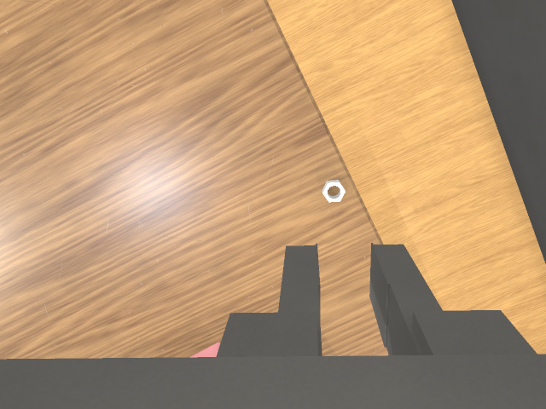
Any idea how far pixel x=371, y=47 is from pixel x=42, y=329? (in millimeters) My estimate is 766 mm.
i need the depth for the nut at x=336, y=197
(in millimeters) Roughly 269 mm from the viewpoint.
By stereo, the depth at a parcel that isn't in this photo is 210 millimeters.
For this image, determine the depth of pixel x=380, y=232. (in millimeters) Pixel x=380, y=232 sits about 957 mm away.
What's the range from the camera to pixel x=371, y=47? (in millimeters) The camera is 842 mm from pixel x=371, y=47.
